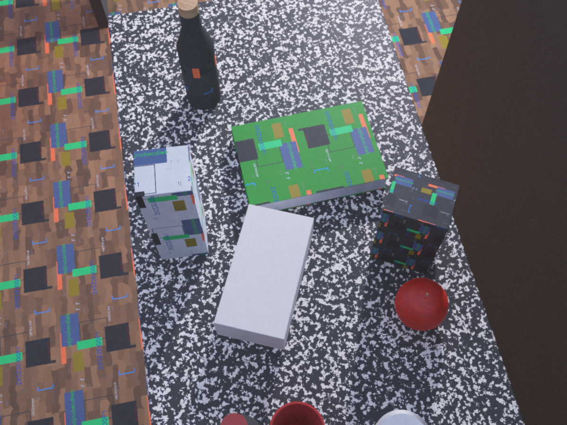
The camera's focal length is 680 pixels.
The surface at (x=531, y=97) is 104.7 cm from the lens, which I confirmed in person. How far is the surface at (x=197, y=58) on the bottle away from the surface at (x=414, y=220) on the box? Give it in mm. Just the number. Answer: 367
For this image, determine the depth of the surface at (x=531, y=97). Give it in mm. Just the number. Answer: 1047
